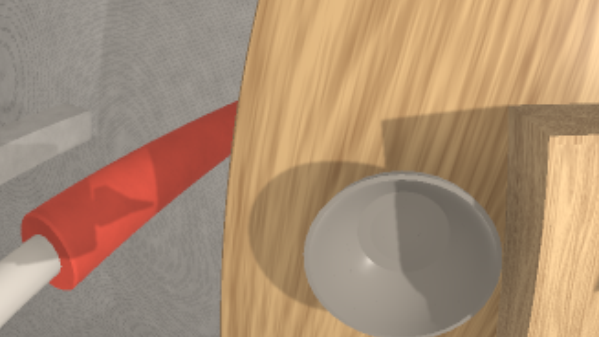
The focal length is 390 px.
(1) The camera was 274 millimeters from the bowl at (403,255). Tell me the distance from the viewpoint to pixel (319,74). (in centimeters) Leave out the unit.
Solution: 25
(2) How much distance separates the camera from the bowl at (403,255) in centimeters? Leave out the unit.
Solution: 27.4
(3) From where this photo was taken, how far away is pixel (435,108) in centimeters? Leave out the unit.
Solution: 23.7
